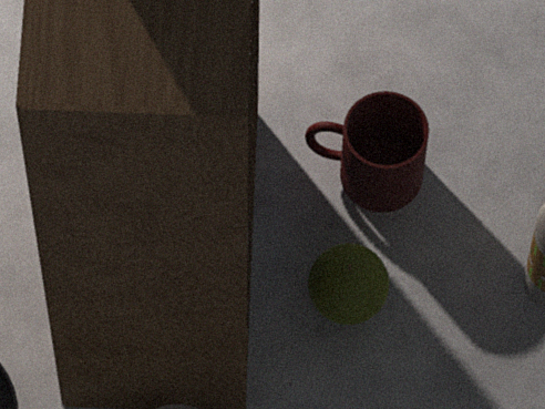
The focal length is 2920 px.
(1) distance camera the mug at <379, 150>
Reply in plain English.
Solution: The distance between the lens and the mug at <379, 150> is 2.85 m.
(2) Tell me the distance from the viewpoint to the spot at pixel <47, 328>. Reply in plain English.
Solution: The z-distance from the camera to the spot at pixel <47, 328> is 2.77 m.
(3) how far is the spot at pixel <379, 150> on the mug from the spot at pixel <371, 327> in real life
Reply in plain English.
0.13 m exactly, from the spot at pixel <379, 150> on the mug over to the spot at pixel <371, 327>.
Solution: A straight line from the spot at pixel <379, 150> on the mug to the spot at pixel <371, 327> would be 0.13 m long.
